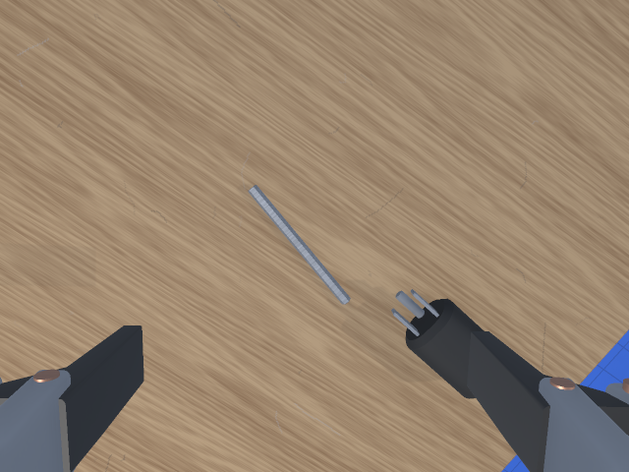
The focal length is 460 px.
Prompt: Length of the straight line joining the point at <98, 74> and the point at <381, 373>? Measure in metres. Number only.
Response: 0.2

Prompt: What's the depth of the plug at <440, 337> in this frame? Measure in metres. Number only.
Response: 0.205

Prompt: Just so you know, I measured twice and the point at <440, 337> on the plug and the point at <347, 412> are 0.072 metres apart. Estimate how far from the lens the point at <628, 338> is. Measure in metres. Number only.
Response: 0.899

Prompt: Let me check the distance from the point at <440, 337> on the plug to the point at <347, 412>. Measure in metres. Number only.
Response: 0.072

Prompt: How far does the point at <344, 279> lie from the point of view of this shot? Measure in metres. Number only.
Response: 0.227

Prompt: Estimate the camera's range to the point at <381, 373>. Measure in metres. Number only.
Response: 0.237

